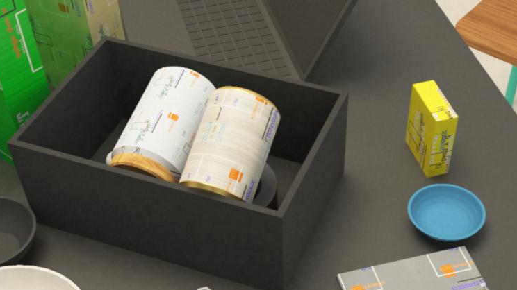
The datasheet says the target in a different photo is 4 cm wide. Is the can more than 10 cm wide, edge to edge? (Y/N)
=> N
